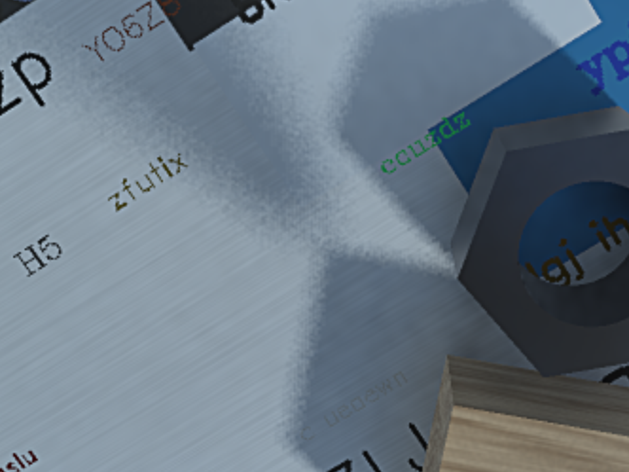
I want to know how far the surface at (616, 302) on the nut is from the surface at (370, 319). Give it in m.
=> 0.037 m
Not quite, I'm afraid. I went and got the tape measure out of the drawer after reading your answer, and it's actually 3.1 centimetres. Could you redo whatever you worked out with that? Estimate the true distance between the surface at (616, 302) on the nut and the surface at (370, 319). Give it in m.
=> 0.031 m
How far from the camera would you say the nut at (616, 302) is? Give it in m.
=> 0.12 m
